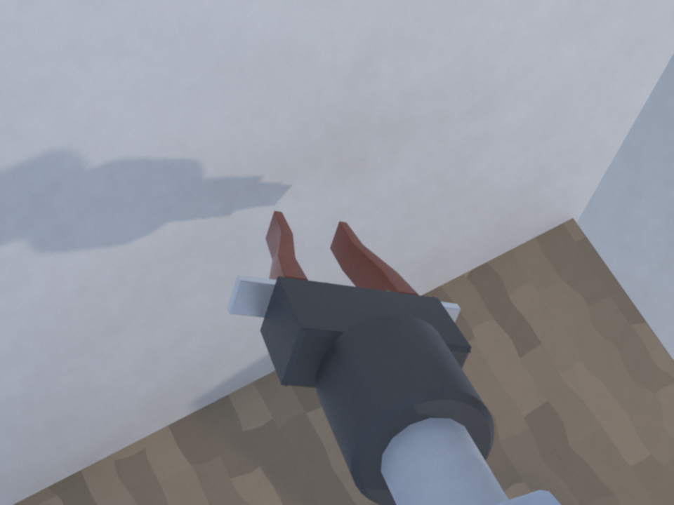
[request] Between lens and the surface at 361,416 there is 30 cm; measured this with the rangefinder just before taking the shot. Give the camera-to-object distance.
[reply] 30 cm
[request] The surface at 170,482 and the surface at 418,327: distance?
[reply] about 35.9 cm
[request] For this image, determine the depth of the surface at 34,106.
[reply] about 30.7 cm
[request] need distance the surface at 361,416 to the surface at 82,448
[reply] about 35.1 cm
